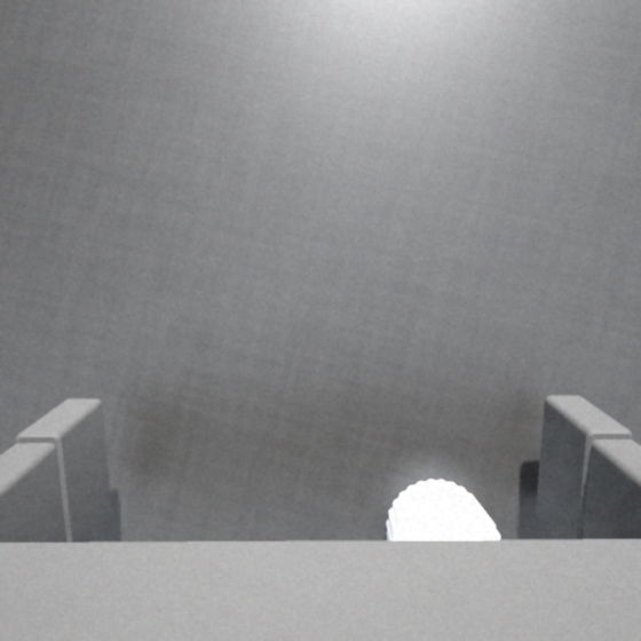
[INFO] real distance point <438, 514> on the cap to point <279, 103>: 9 cm.
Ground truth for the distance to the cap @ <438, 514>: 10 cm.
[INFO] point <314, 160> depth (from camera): 12 cm.
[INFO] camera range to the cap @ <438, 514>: 10 cm.
